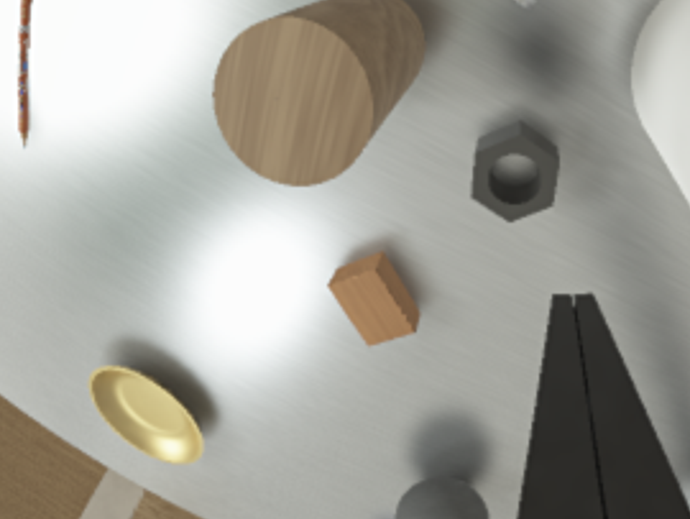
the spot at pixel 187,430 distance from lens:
37.1 centimeters
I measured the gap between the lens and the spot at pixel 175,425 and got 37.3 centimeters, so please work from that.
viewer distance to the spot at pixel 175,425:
37.3 centimeters
